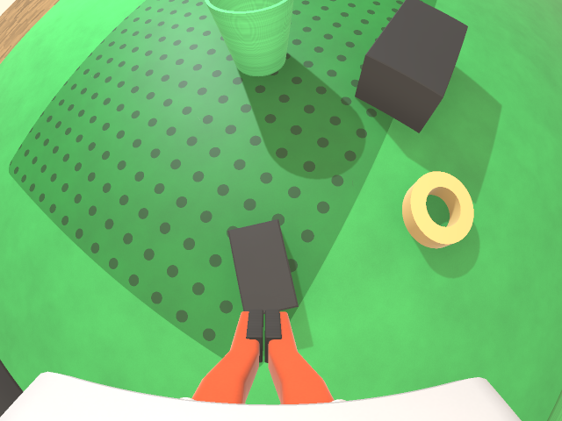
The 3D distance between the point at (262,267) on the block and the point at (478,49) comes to 365 millimetres.
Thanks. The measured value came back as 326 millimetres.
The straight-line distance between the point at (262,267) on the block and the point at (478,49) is 326 millimetres.
